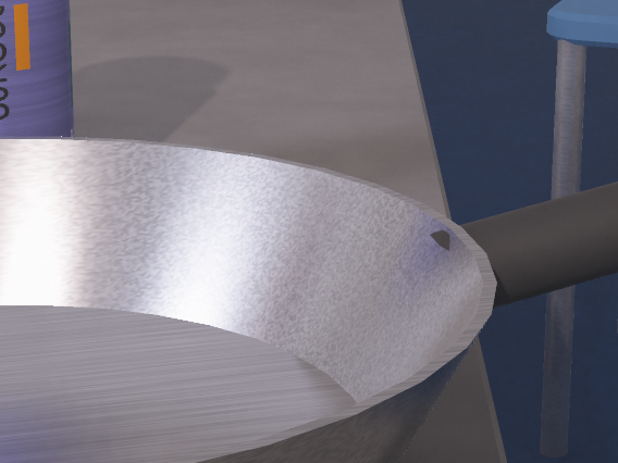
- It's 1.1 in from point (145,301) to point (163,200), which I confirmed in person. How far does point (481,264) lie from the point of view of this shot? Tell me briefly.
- Relative to the camera, point (481,264) sits at a depth of 16.6 in.
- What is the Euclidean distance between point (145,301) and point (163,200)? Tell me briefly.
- The straight-line distance between point (145,301) and point (163,200) is 1.1 in.
